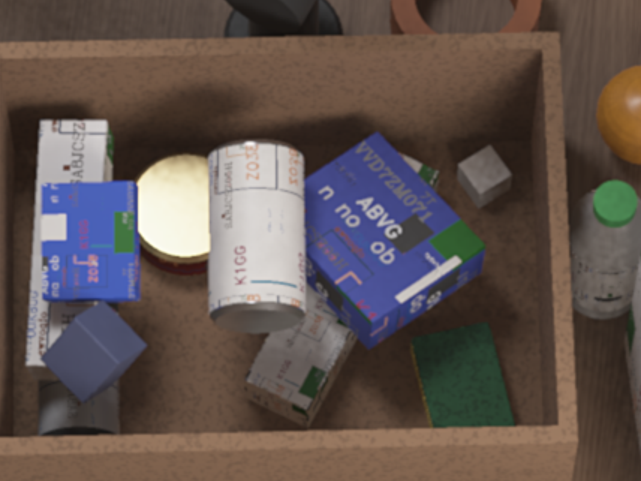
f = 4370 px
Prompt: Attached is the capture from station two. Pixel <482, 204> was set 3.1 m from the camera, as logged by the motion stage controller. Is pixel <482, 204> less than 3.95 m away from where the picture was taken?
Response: yes

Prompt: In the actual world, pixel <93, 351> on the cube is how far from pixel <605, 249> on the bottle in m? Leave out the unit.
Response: 0.36

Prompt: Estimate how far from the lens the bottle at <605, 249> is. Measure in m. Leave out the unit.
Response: 2.97

